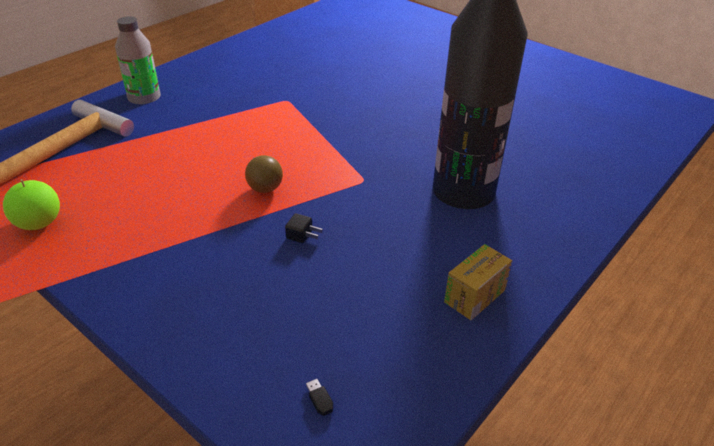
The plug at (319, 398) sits 60.7cm from the camera.
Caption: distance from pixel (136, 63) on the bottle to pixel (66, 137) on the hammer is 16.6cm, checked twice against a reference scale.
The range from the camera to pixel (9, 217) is 77cm.
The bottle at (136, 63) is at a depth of 100cm.
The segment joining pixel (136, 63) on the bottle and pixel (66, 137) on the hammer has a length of 16.6cm.
